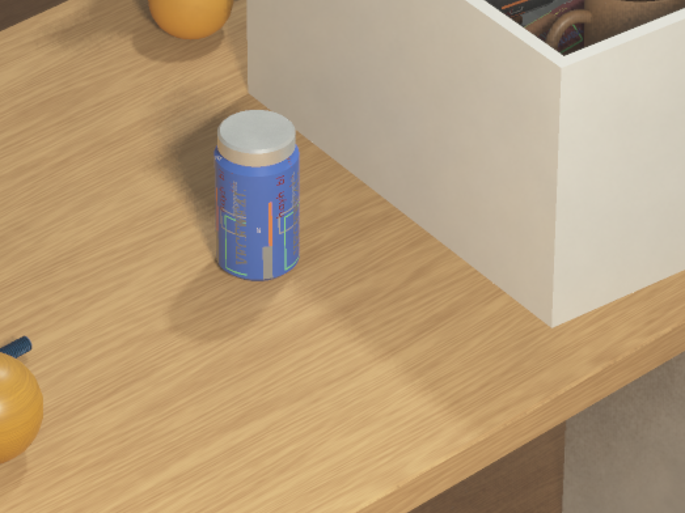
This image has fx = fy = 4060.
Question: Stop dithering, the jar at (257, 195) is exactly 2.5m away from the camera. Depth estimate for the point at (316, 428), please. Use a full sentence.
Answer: The camera depth at the point at (316, 428) is 2.42m.

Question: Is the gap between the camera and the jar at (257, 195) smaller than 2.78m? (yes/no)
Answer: Yes.

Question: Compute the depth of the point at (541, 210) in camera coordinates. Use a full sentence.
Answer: The range from the camera to the point at (541, 210) is 2.47m.

